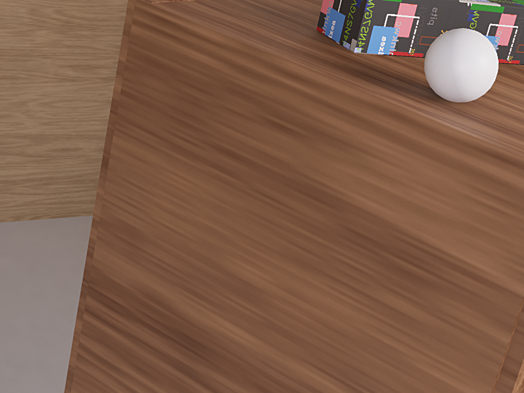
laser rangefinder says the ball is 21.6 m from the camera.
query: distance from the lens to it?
I think there's been a mix-up: it looks like 21.6 inches, not 21.6 m.
